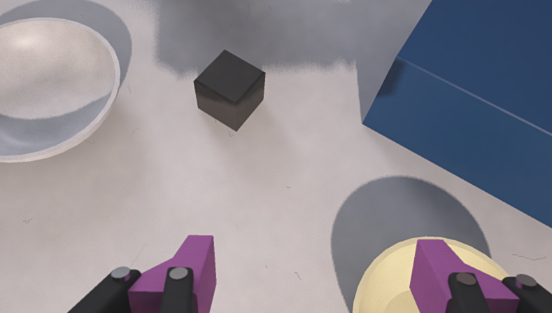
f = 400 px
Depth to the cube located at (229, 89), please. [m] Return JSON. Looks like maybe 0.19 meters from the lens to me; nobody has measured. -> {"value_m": 0.25}
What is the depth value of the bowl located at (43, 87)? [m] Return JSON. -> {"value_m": 0.27}
